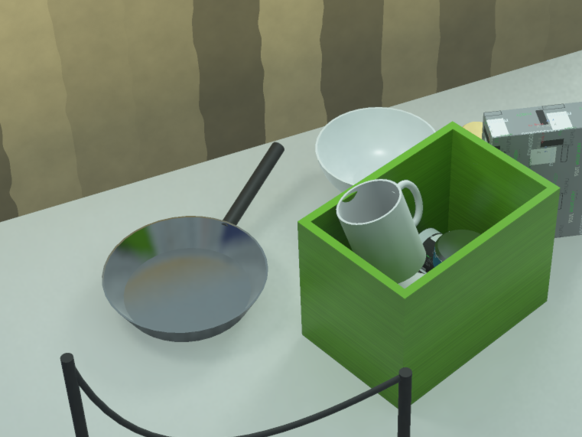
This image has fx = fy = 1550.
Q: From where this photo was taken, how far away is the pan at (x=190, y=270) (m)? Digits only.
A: 2.31
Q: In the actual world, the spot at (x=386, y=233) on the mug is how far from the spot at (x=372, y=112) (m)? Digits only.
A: 0.47
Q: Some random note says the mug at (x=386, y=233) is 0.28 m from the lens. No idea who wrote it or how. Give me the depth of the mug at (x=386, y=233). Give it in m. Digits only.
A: 2.04
